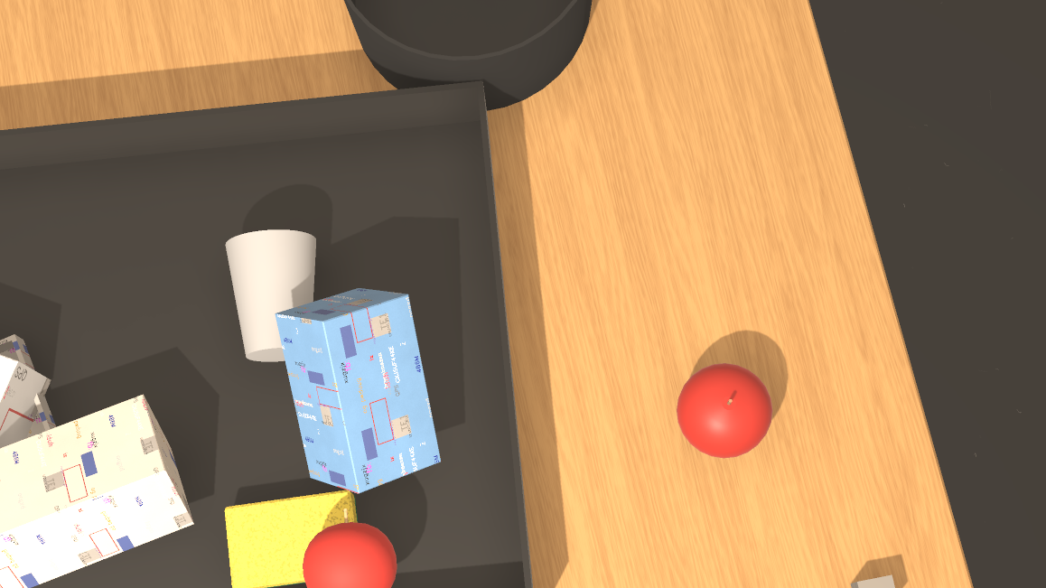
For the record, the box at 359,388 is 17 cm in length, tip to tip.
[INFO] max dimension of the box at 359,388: 17 cm.
